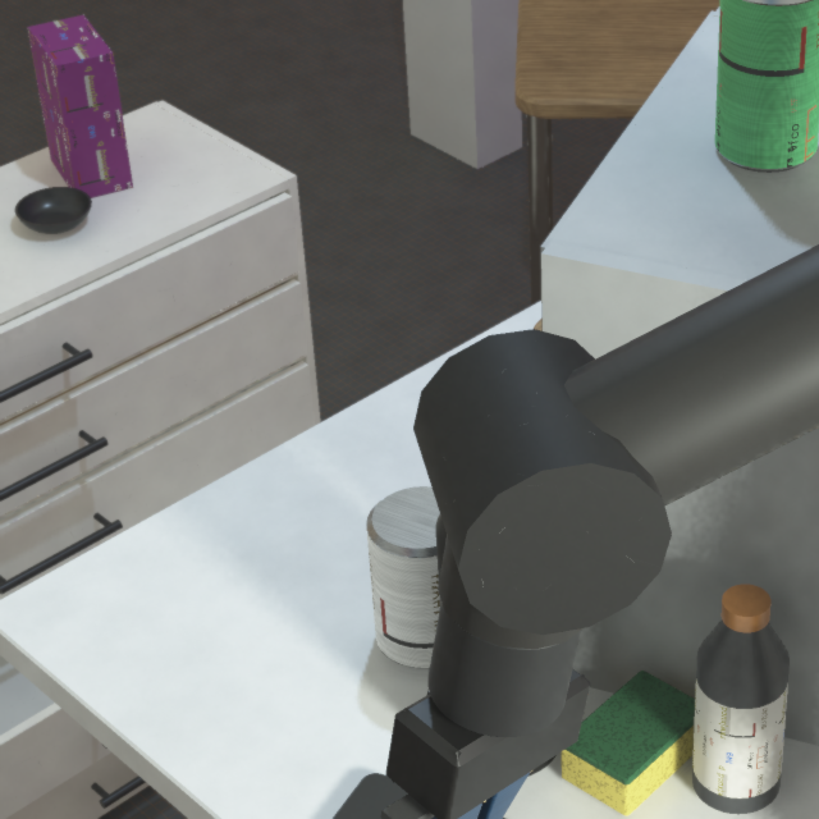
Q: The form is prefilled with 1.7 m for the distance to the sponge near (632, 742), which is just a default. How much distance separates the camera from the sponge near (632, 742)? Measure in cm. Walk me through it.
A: Actual size ≈ 6.3 cm
Edges: (599, 707), (666, 778)
Size in pixels = √((666 − 599)² + (778 − 707)²) = 98 px
Focal length ≈ 2120 px
Distance = focal length × actual size / size in pixels = 2120 × 6.3 / 98 = 136.3 cm
